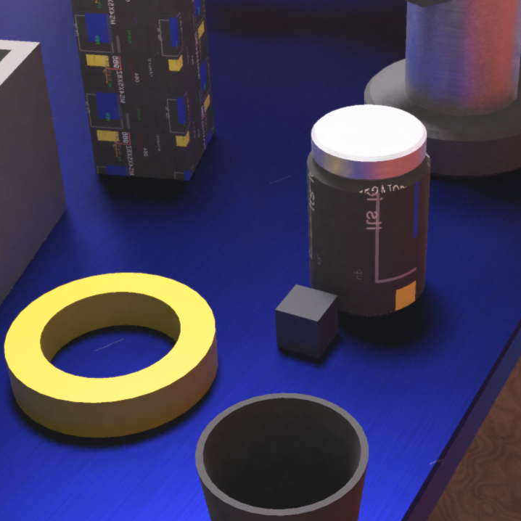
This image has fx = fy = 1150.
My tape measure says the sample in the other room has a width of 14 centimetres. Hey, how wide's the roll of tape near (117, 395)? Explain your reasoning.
Depth ≈ 61.1 cm
Edge pixels: (9, 371), (216, 338)
Size in pixels = √((216 - 9)² + (371 - 338)²) = 210 px
Actual size = depth × size in pixels / focal length = 61.1 × 210 / 1150 = 11.2 cm
